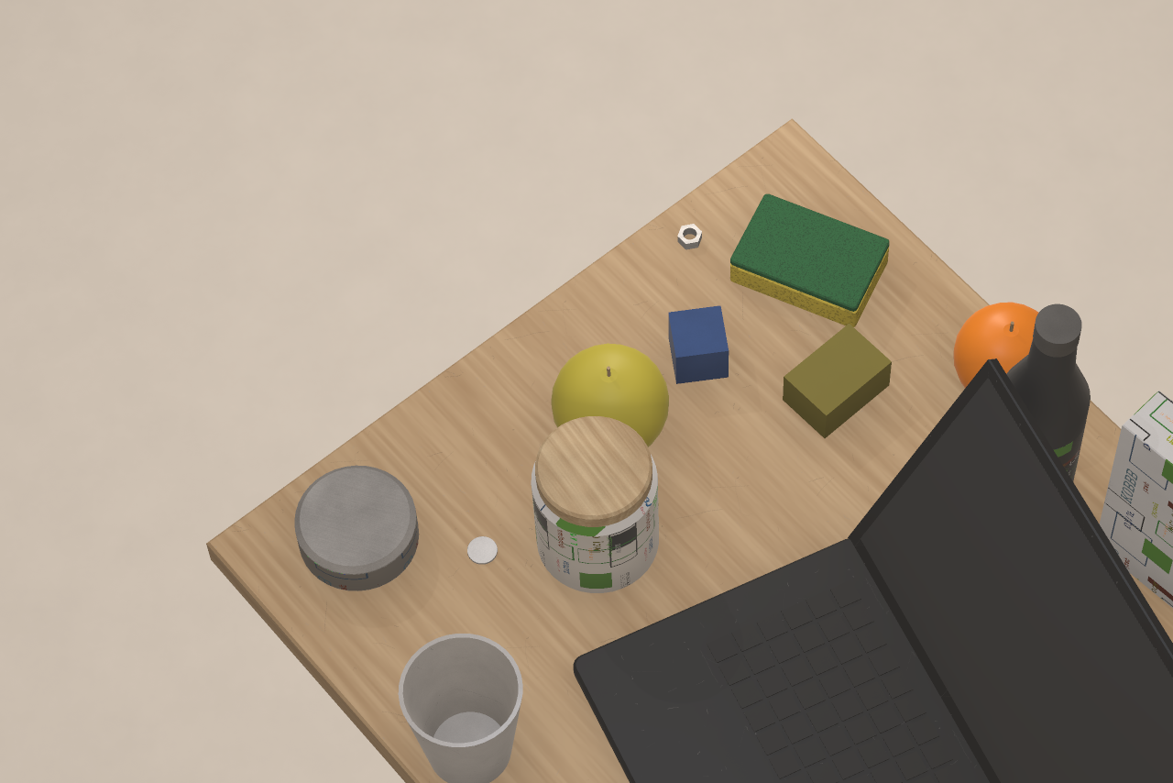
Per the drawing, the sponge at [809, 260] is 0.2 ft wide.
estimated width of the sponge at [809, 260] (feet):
0.2
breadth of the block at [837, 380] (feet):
0.2
